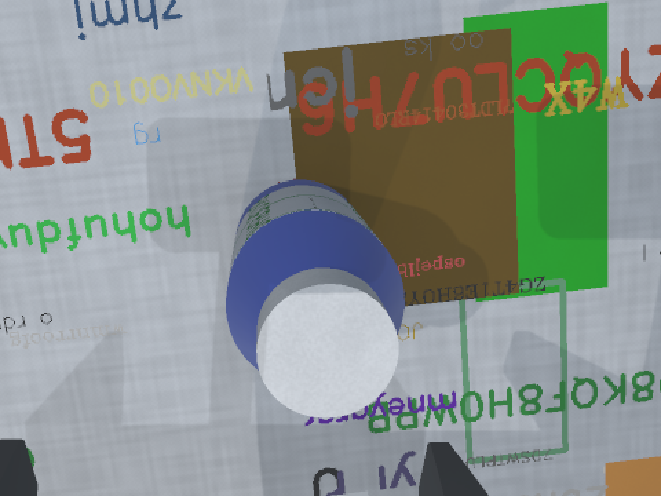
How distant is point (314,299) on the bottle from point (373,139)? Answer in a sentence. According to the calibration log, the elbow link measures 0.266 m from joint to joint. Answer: A straight line from point (314,299) on the bottle to point (373,139) would be 0.112 m long.
